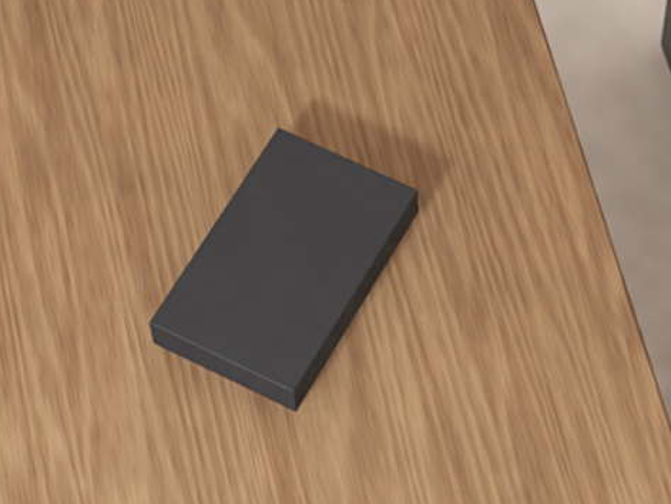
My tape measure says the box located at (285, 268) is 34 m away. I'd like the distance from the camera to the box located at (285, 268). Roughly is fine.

Roughly 1.3 m. The 34 m figure must have the wrong number or unit.

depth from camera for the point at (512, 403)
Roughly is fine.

The point at (512, 403) sits about 1.3 m away.

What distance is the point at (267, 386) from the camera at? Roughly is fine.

It's 1.3 m away.

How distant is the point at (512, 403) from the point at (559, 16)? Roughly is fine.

It's about 1.3 m.

